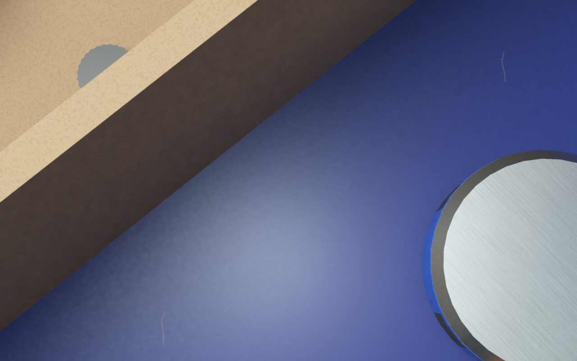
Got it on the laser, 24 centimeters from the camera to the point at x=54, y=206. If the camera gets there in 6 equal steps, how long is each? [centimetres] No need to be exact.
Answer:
4 centimeters
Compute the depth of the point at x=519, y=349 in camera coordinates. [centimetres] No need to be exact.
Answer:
Roughly 28 centimeters
